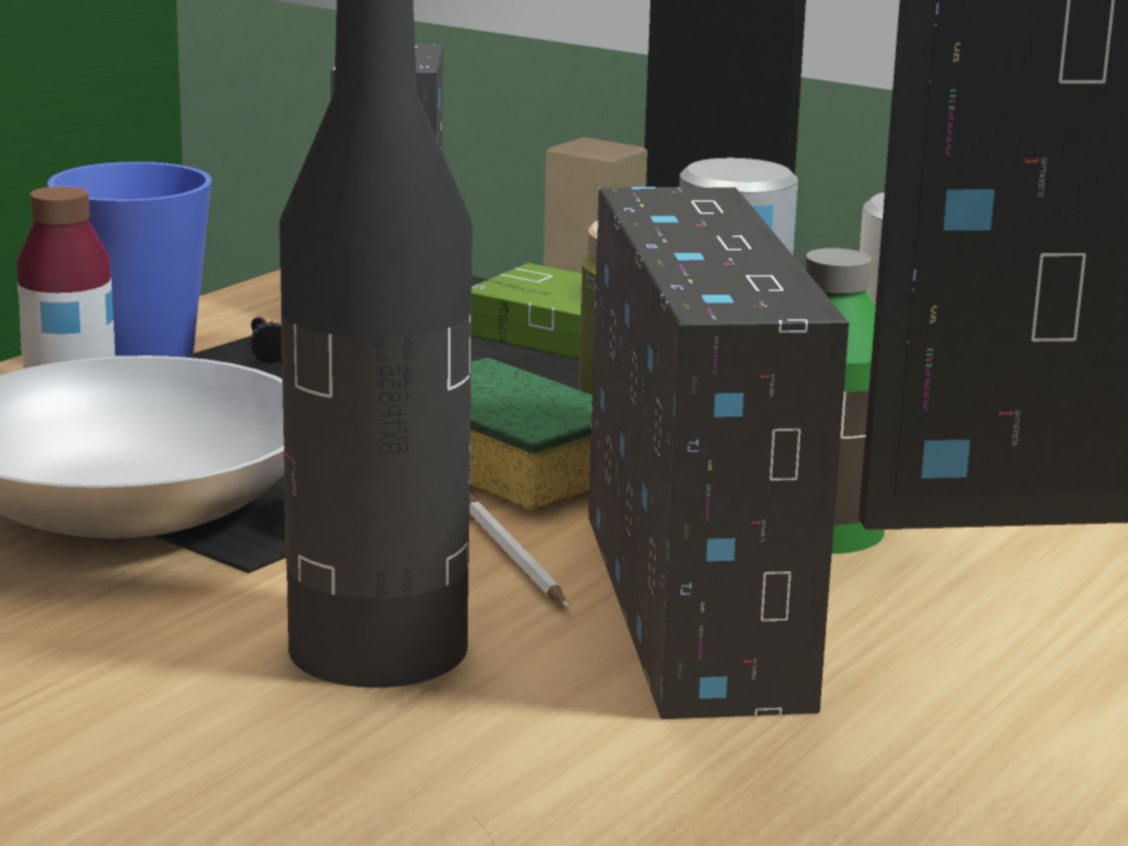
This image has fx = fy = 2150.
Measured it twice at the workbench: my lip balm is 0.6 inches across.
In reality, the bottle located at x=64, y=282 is 1.9 inches wide.
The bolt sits 48.9 inches from the camera.
